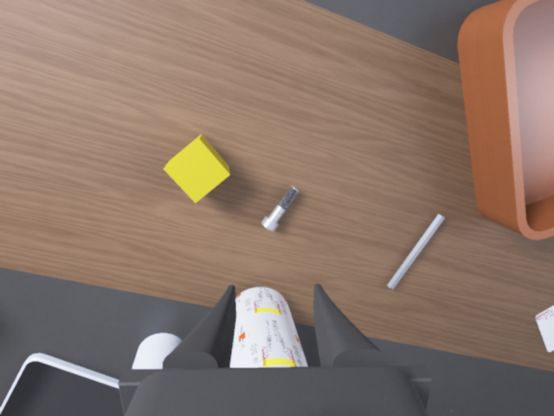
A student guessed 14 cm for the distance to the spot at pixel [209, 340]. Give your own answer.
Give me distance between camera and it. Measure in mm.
Approximately 109 millimeters.

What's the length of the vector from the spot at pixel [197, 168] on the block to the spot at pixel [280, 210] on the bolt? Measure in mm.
73 millimeters

